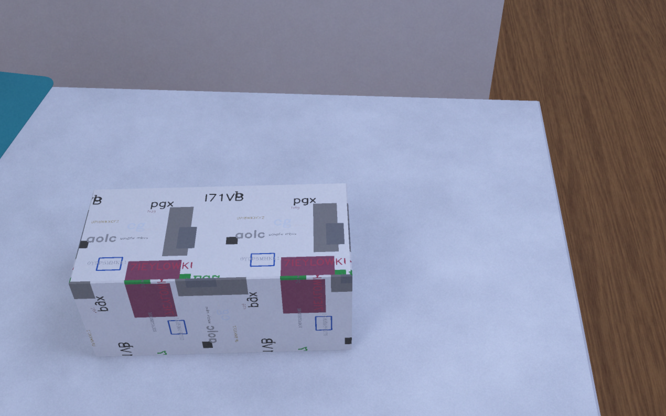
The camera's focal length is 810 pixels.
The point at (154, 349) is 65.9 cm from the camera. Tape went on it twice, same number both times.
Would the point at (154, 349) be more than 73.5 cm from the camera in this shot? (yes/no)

no

